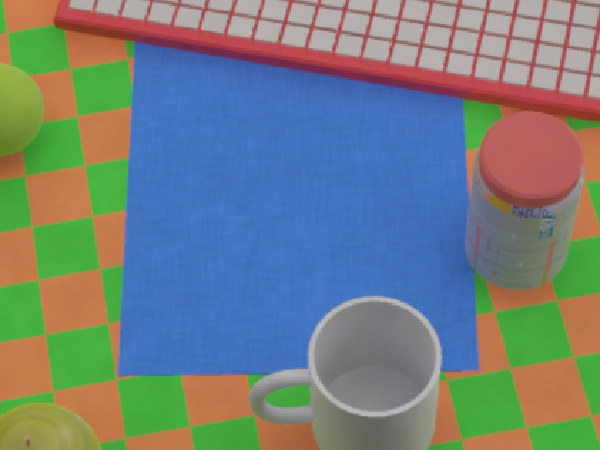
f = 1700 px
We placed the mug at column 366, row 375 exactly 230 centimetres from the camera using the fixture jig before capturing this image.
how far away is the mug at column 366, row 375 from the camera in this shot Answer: According to the information above, 230 centimetres.
